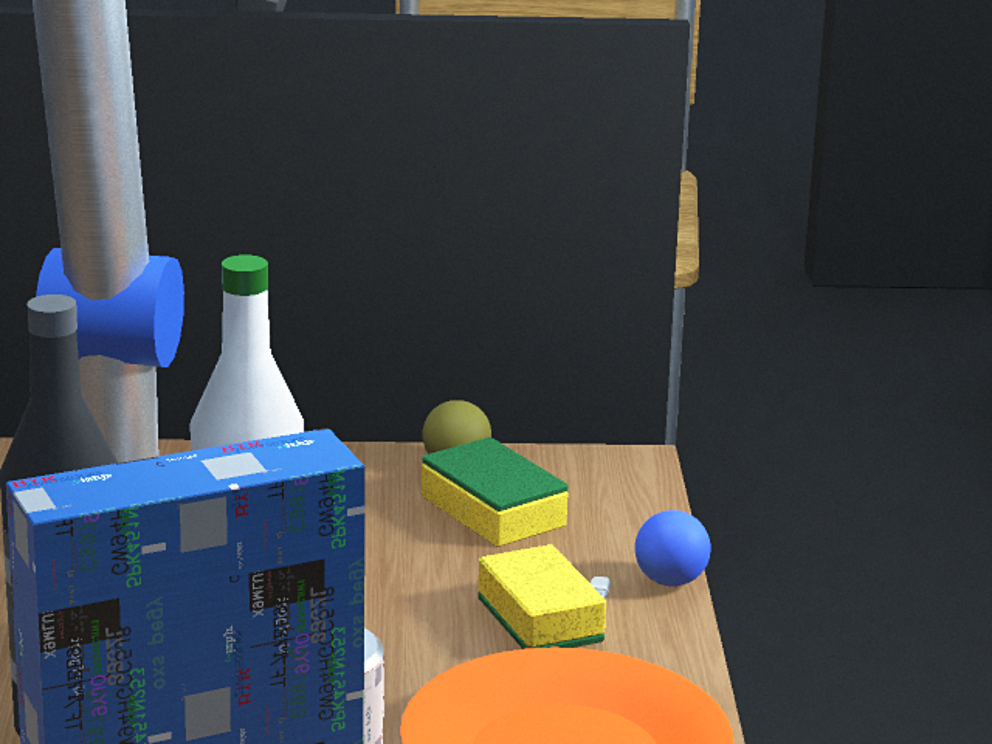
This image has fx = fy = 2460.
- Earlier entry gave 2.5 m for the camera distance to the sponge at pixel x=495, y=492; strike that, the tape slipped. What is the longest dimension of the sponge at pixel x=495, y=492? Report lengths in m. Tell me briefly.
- About 0.12 m, I think.
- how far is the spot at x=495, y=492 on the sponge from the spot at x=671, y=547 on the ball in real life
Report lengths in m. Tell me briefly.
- ~0.16 m
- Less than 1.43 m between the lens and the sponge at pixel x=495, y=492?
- no
